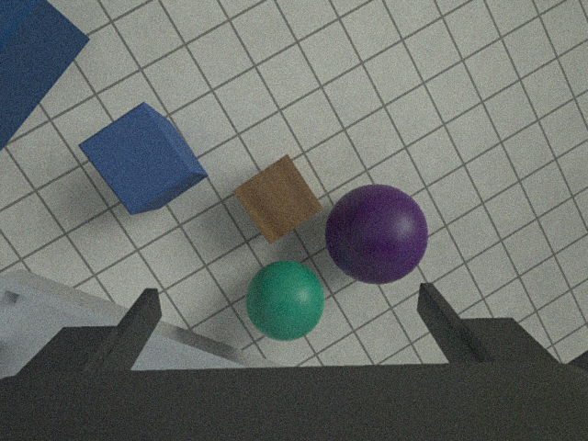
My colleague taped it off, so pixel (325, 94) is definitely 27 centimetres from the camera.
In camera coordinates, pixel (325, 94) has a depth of 27 centimetres.
